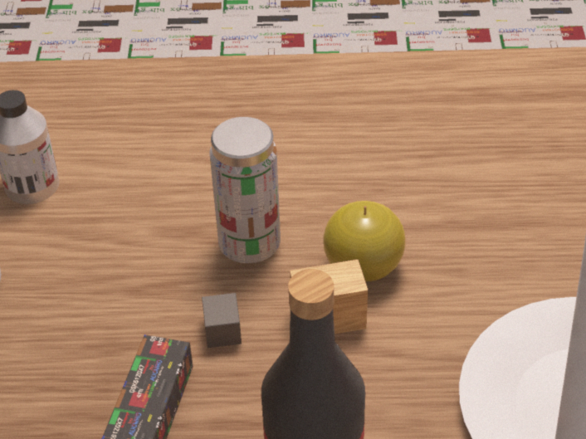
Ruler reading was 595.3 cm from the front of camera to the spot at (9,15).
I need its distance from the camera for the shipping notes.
595.3 cm
